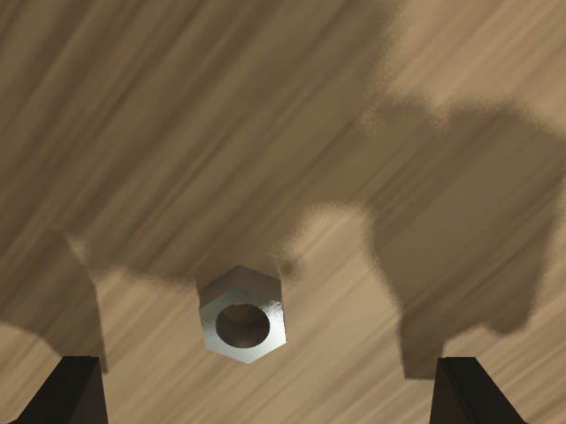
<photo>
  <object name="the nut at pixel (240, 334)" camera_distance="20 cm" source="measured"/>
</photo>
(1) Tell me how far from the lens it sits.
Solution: 20 cm
